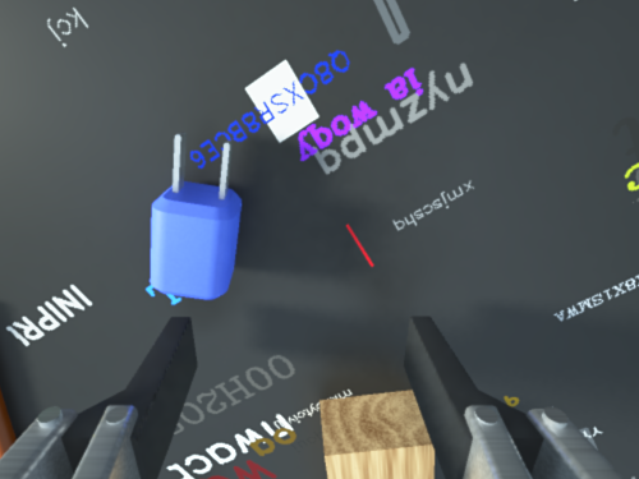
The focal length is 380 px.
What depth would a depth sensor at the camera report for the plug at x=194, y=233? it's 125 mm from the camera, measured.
125 mm.
